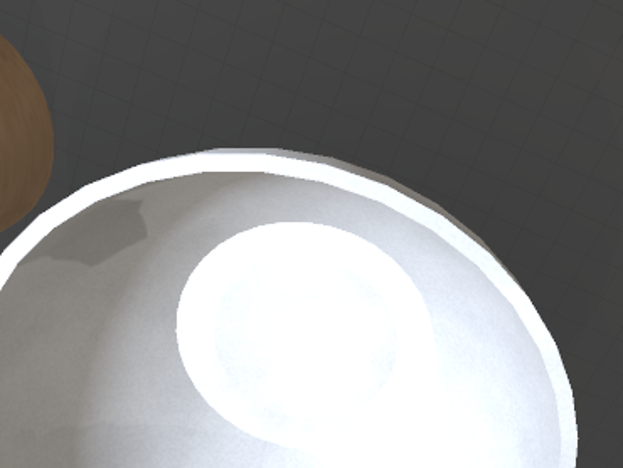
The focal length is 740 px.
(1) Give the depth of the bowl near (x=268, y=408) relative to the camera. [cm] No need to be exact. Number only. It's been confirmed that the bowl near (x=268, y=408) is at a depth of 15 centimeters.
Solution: 15
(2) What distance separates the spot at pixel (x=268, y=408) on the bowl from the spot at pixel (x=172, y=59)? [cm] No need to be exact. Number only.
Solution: 7
